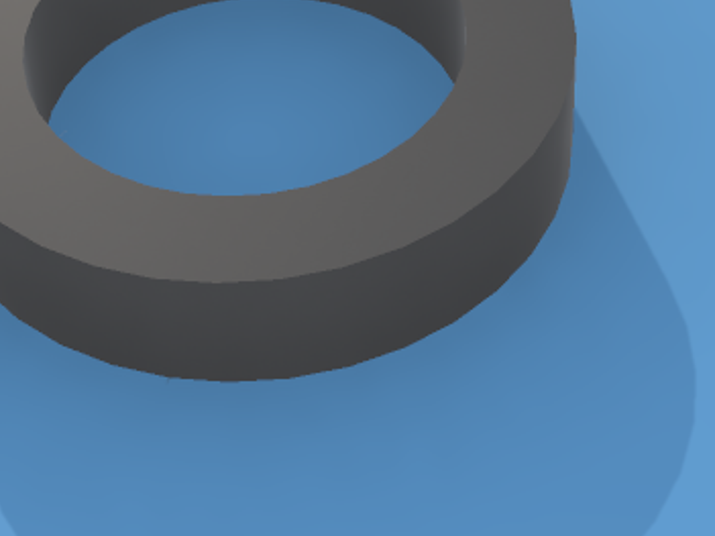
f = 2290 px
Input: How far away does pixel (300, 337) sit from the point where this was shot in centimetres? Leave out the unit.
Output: 36
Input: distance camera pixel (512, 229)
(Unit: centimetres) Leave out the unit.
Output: 38
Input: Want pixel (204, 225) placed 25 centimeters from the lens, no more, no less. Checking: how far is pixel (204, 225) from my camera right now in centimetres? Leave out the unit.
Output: 36
